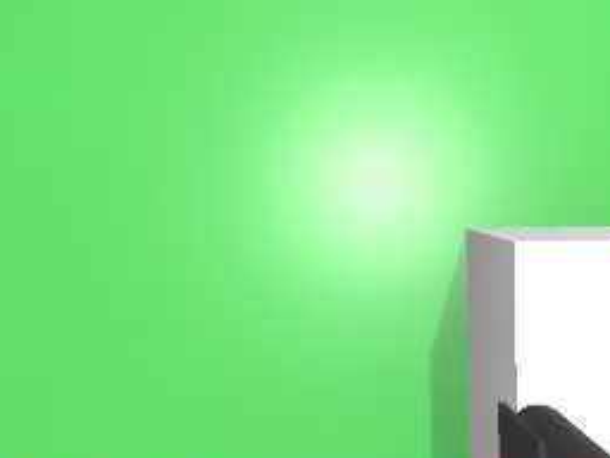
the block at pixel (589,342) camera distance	205 millimetres
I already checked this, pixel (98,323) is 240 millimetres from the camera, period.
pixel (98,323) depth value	240 millimetres
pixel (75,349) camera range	240 millimetres
